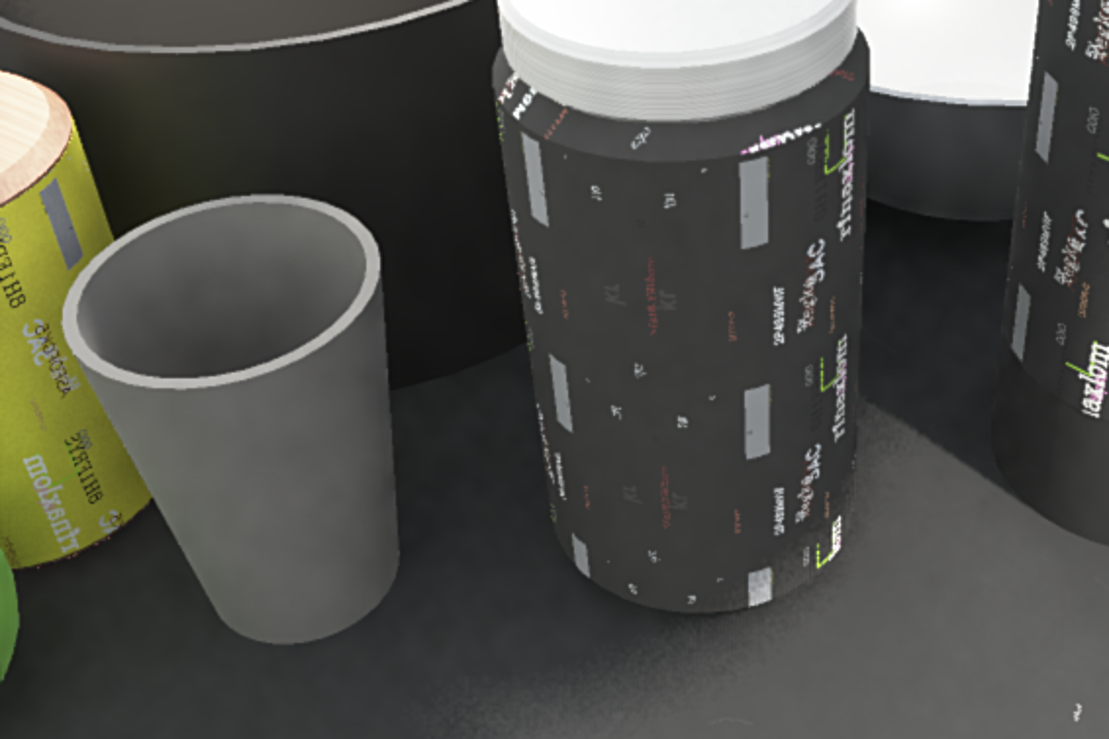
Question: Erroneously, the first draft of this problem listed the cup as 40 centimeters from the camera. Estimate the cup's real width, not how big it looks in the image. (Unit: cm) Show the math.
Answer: Distance ~ 32.9 cm
Edge pixels: (146, 480), (384, 349)
Size in pixels = sqrt((384 - 146)**2 + (480 - 349)**2) = 272 px
Focal length ~ 1500 px
Physical size = distance * size in pixels / focal length = 32.9 * 272 / 1500 = 6.0 cm
